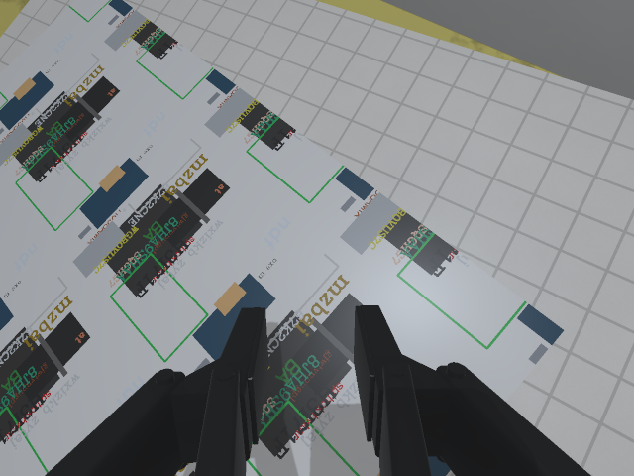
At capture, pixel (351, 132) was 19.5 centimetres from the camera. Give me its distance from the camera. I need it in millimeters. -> 195 millimeters
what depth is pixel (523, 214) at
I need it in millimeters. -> 169 millimeters
